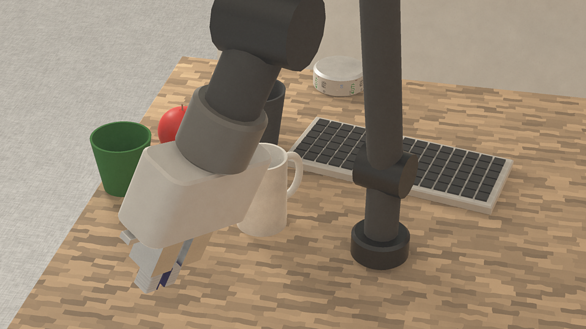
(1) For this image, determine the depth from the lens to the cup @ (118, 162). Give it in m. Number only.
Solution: 1.37
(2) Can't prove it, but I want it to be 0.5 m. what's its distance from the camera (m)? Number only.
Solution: 1.37
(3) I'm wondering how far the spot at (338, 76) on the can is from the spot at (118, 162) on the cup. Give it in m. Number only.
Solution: 0.42
